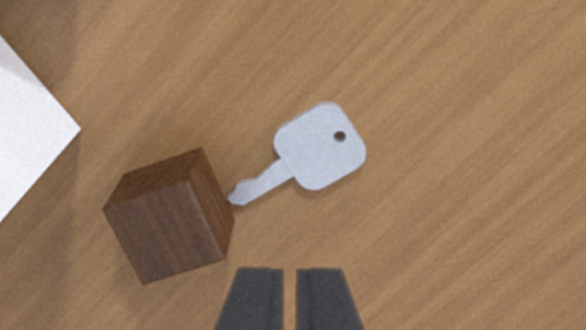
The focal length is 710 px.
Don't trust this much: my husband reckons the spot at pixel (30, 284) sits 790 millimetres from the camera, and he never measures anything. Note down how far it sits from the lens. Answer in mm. 254 millimetres.
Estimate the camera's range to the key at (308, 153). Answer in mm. 226 millimetres.
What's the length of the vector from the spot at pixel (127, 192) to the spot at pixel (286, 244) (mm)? 59 millimetres.
